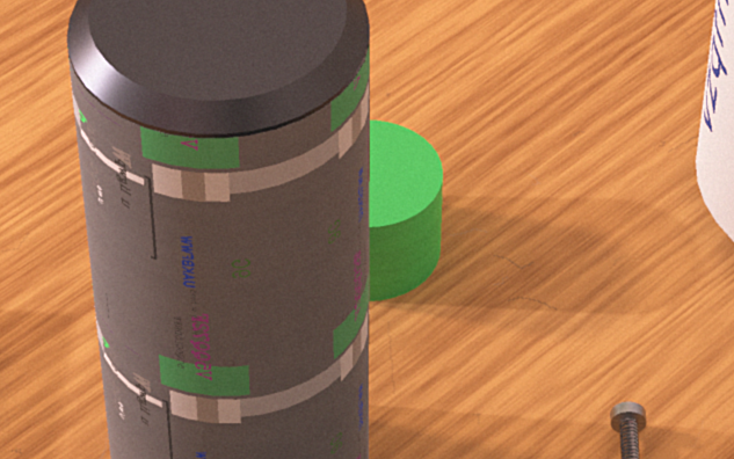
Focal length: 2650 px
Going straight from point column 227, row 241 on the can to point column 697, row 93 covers 20.9 cm.
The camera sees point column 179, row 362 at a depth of 48.8 cm.
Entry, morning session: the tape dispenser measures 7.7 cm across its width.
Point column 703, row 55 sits 65 cm from the camera.
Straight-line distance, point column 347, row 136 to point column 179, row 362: 5.8 cm.
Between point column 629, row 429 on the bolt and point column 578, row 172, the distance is 8.3 cm.
